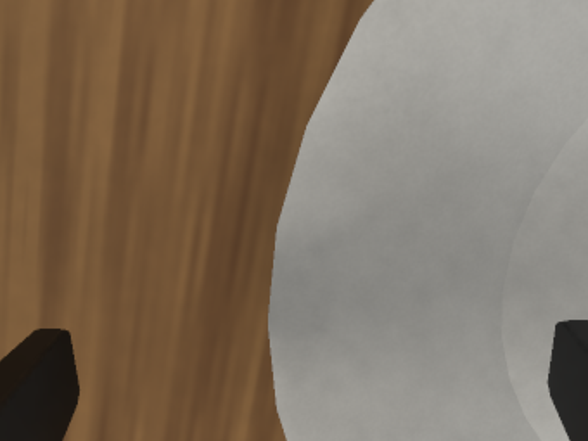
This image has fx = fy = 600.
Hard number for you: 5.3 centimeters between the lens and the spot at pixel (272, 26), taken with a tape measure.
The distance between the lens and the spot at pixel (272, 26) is 5.3 centimeters.
